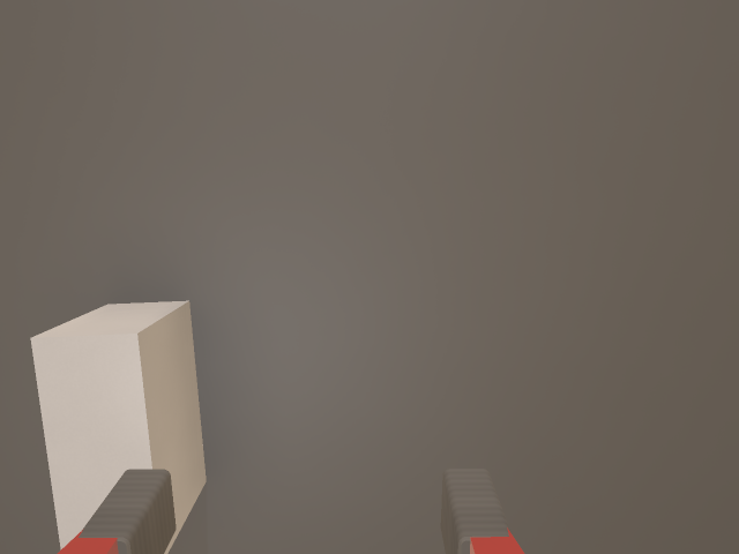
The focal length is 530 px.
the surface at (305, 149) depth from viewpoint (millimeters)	220
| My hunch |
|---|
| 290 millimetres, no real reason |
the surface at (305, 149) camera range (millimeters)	220
